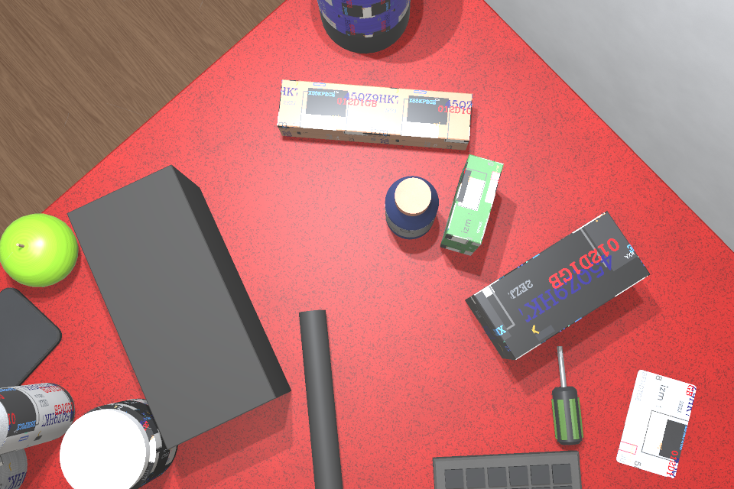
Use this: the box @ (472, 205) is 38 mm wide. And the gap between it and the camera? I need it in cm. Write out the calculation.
Actual span = 3.8 cm (as stated)
Edge pixels: (453, 200), (490, 210)
Span in the image = √((490 - 453)² + (210 - 200)²) = 38 px
Focal length ≈ 770 px
Distance = focal length · actual span / span in the image = 770 · 3.8 / 38 = 77.0 cm
